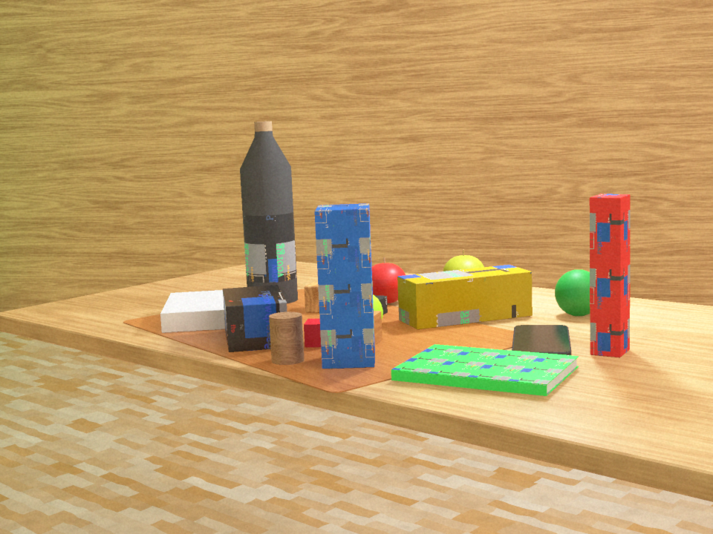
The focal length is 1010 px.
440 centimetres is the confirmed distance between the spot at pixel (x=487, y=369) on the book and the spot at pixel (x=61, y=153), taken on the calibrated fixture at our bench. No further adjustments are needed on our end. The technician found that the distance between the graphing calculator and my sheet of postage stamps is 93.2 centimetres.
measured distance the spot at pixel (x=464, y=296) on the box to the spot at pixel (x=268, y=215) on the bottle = 40 centimetres
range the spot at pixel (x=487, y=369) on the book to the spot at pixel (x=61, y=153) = 440 centimetres
